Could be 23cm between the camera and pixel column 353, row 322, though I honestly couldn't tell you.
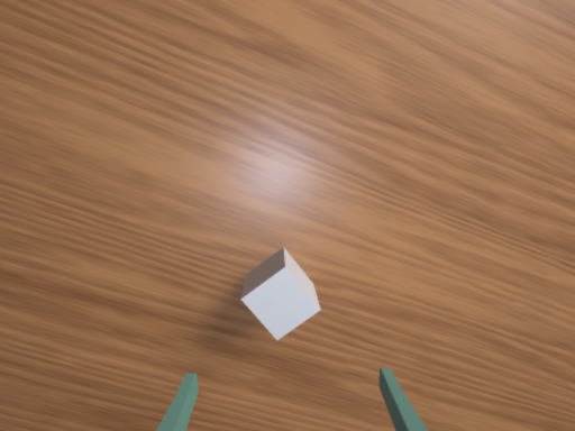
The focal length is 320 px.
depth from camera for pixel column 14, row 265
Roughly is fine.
Its depth is about 22cm.
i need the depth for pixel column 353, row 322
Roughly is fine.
Close to 24cm.
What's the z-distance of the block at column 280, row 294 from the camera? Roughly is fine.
Approximately 19cm.
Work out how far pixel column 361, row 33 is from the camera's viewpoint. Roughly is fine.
19cm from the camera.
